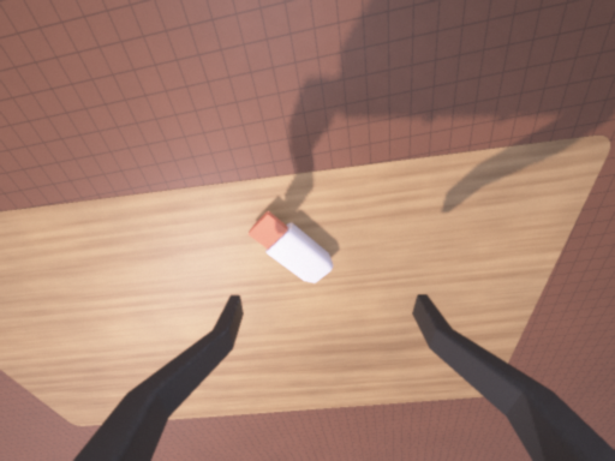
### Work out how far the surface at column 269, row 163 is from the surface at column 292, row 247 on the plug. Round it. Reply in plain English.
roughly 5 centimetres

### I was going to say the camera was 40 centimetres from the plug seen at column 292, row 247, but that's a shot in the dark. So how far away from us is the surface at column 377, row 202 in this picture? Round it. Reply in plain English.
14 centimetres, roughly.

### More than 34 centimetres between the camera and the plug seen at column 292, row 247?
no

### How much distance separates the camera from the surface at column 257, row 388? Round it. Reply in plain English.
I'd estimate 24 centimetres.

